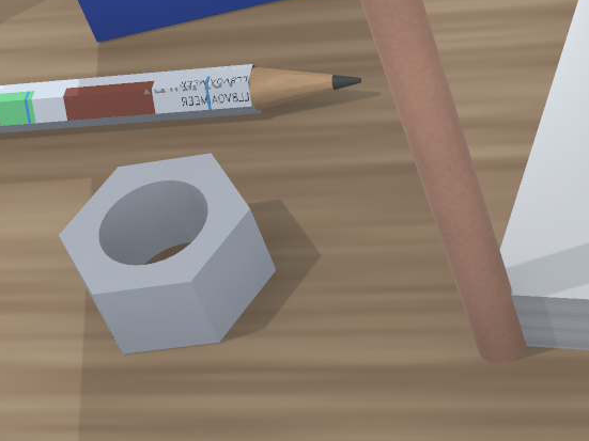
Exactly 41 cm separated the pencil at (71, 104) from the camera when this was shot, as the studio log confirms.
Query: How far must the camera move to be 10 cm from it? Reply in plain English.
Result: That comes to 31 cm.
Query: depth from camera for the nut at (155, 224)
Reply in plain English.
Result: The depth is 38 cm.
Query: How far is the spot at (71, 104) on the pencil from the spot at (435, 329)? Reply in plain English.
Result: 10.1 cm
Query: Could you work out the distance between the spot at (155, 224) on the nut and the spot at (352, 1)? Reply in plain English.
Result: I get 7.3 cm.
